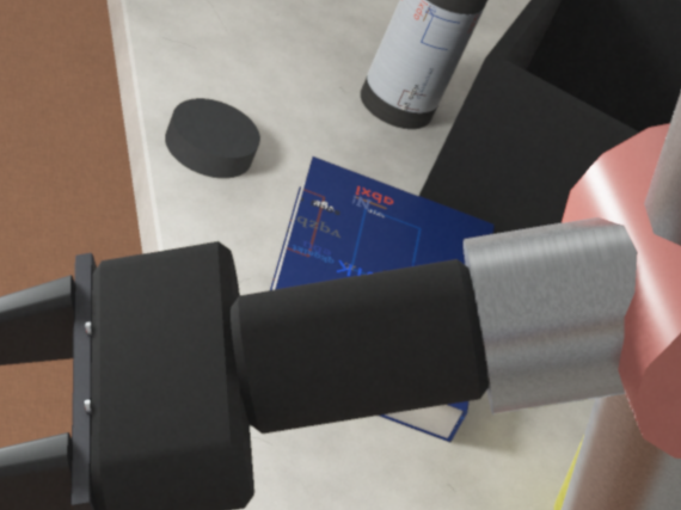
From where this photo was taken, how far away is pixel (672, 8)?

Approximately 131.8 centimeters.

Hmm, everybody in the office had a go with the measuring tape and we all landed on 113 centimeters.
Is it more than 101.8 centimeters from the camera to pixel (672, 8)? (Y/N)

Y.

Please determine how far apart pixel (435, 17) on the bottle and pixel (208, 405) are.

Approximately 62.5 centimeters.

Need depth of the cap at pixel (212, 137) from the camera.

Approximately 102.2 centimeters.

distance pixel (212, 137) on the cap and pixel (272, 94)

Approximately 8.8 centimeters.

